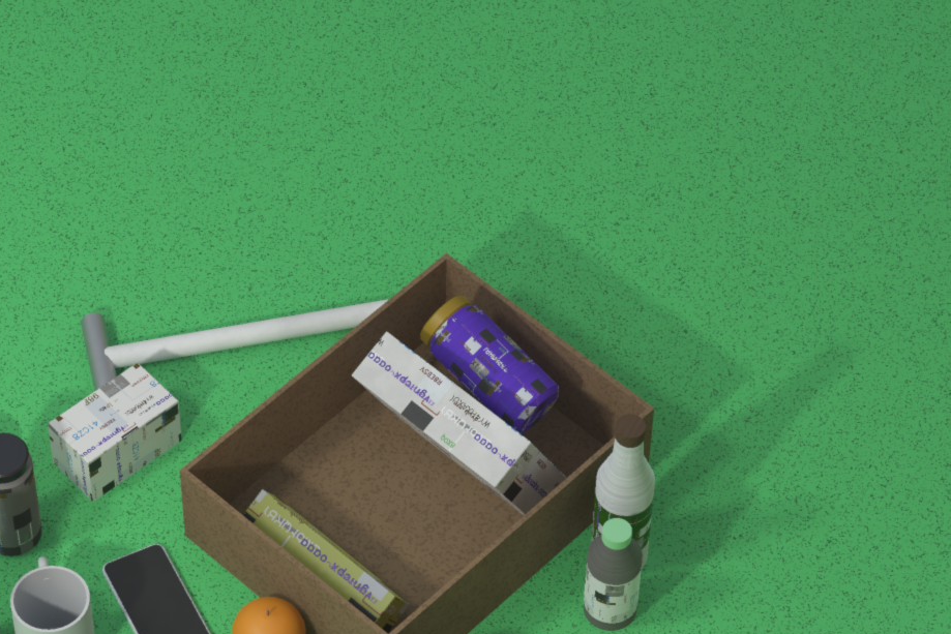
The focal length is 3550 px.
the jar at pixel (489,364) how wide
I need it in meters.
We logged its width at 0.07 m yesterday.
Measured across, the jar at pixel (489,364) comes to 0.07 m.

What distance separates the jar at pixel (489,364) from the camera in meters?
The distance from the camera to the jar at pixel (489,364) is 3.74 m.

